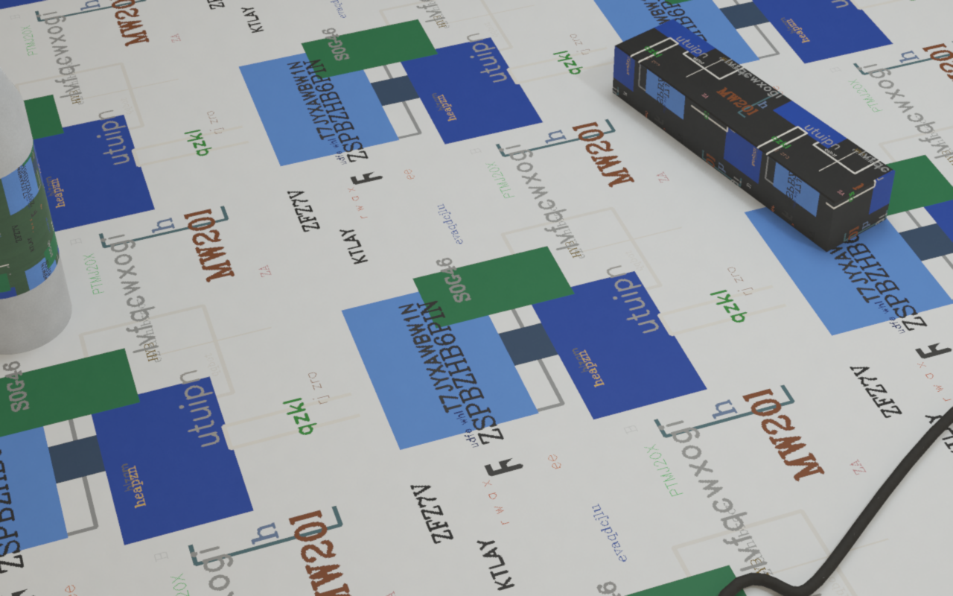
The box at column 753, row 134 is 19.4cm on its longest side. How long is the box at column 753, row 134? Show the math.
Real size ≈ 19.4 cm (given)
No estimate is needed, so the answer is 19.4 cm.
